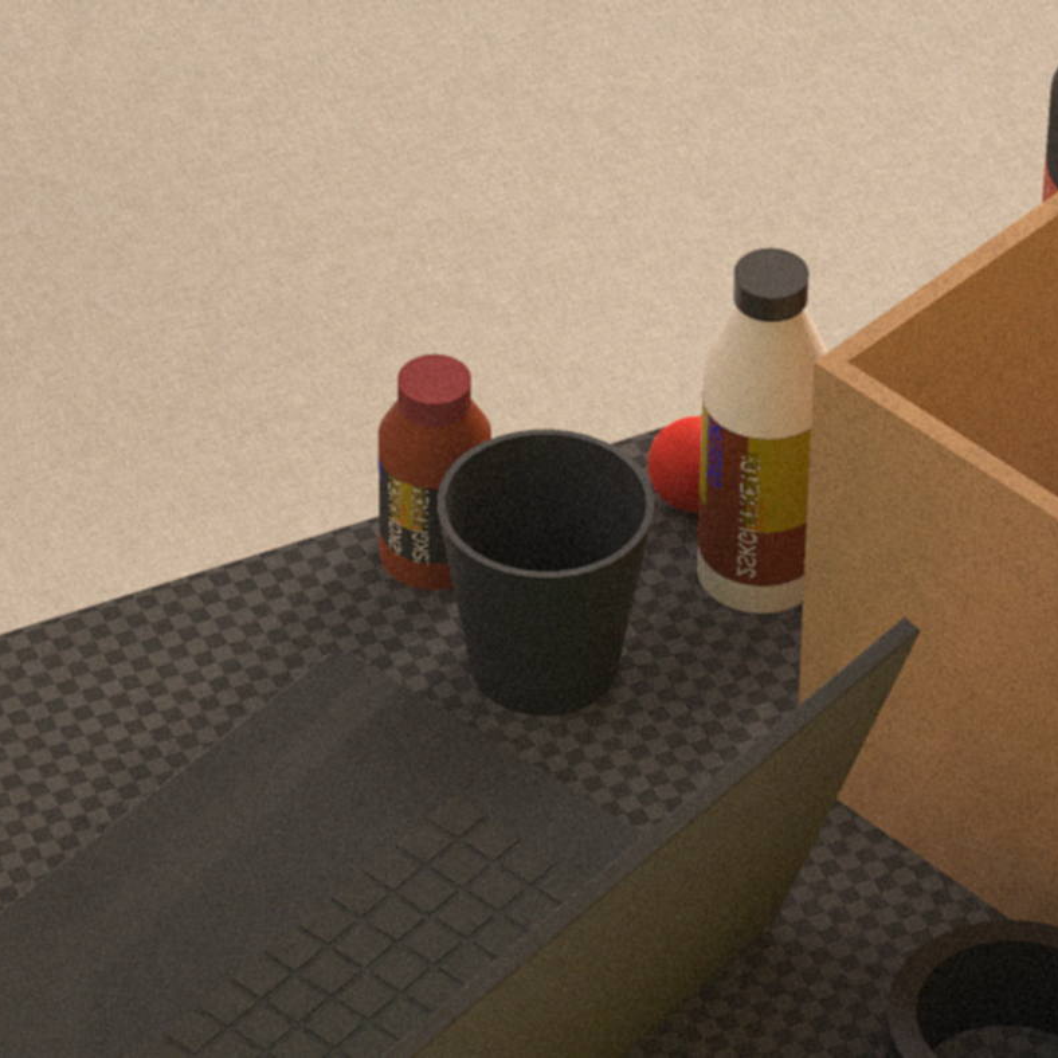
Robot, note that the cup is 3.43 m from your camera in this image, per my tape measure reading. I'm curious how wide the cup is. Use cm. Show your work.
Distance = 343.0 cm (given)
Edge pixels: (451, 572), (639, 572)
Span in the image = 639 - 451 = 188 px
Focal length: about 6830 px
Real span = distance * span in the image / focal length = 343.0 * 188 / 6830 = 9.4 cm
